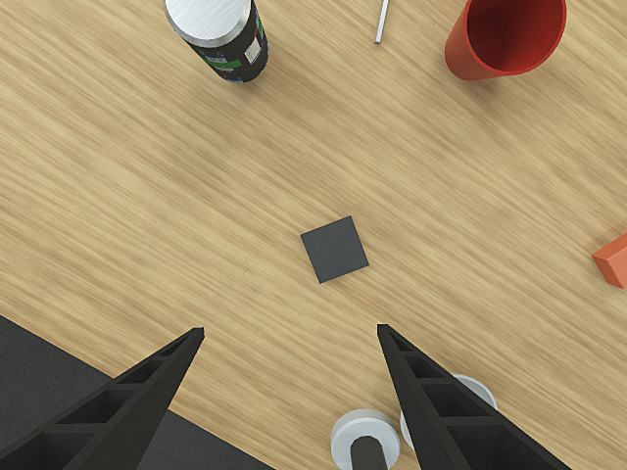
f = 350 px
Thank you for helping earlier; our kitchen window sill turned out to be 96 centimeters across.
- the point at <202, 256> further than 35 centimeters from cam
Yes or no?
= yes
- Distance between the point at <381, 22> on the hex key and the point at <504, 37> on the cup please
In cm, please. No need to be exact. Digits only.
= 13
